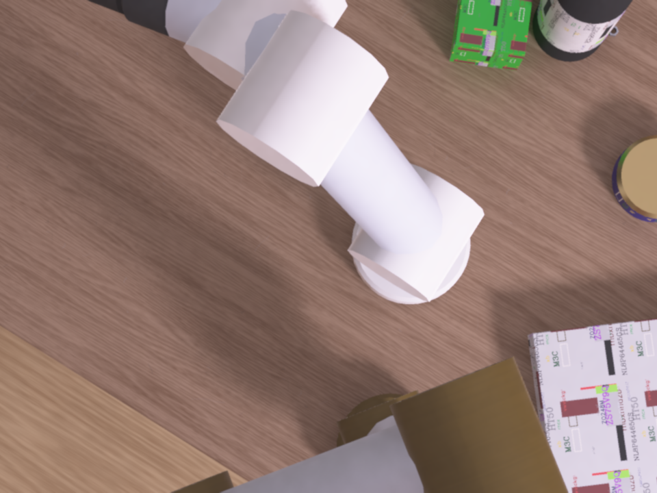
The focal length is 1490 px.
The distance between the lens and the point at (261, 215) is 1.515 m.
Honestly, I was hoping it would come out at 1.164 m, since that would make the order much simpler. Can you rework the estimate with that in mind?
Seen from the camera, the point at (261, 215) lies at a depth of 1.515 m.
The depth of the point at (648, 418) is 1.454 m.
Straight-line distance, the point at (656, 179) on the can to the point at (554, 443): 0.282 m.
